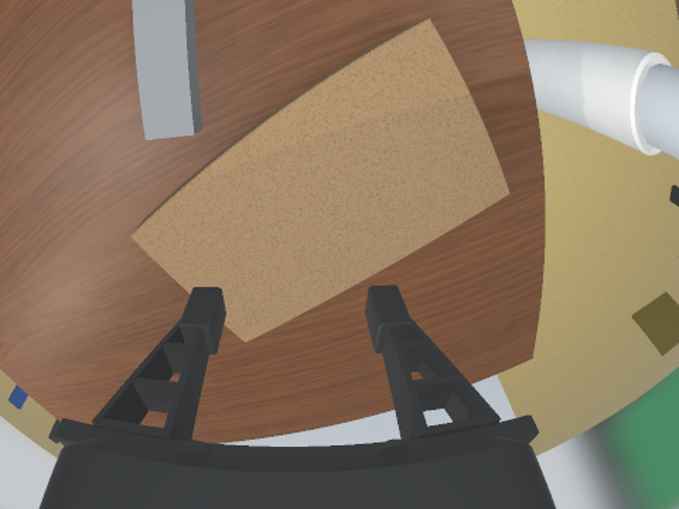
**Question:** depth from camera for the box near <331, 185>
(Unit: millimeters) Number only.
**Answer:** 179

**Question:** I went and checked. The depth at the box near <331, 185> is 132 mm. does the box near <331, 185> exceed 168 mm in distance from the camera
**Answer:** no

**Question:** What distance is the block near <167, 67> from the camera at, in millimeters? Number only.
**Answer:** 103

